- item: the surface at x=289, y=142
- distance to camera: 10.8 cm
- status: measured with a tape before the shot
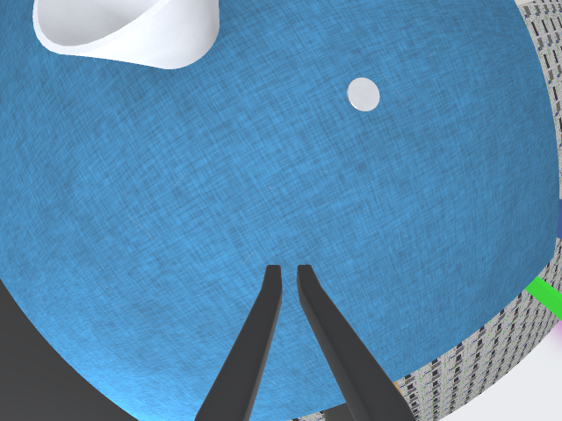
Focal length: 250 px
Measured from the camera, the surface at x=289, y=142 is 10.8 cm away.
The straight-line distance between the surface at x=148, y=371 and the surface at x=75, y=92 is 20.3 cm.
